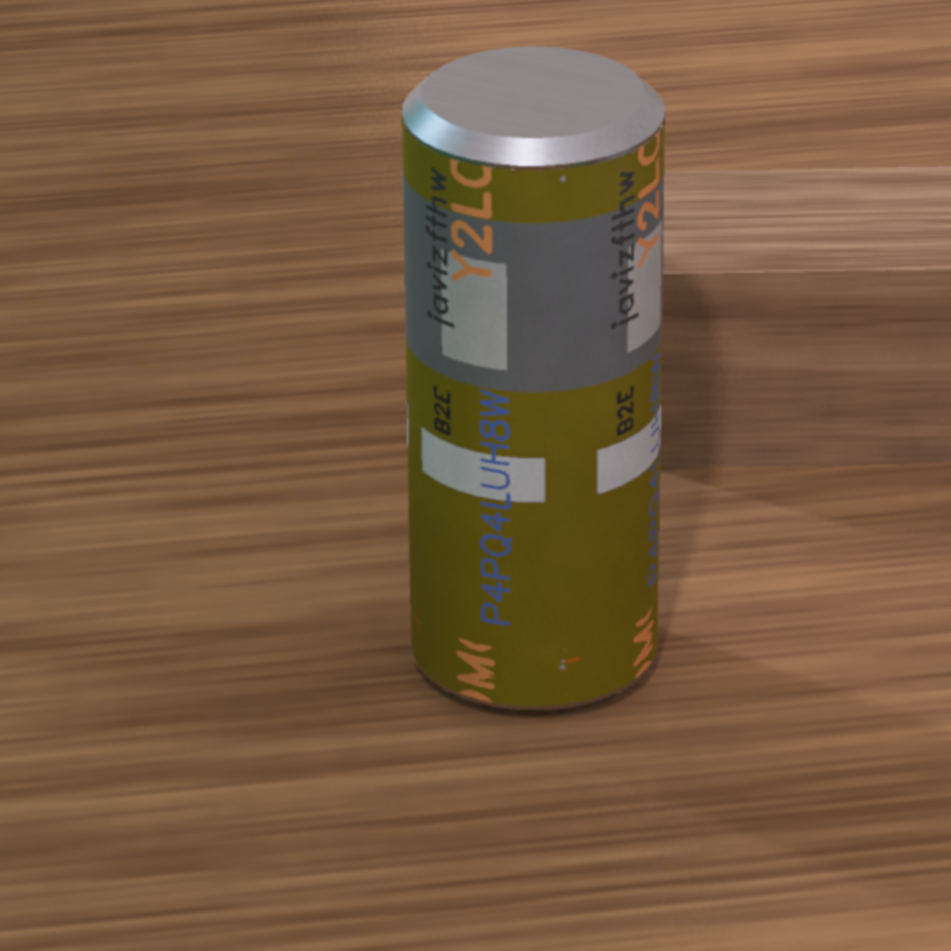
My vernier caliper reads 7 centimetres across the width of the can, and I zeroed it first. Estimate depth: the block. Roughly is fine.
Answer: The camera is 133 centimetres from the block.
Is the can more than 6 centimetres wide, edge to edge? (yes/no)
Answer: Yes
